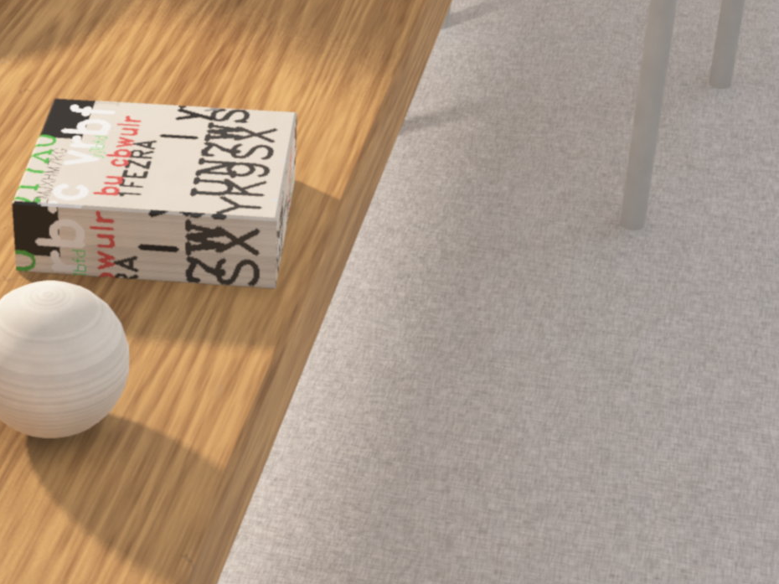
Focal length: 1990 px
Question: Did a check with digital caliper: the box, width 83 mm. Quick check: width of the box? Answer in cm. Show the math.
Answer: True span = 8.3 cm (given)
No estimate is needed, so the answer is 8.3 cm.
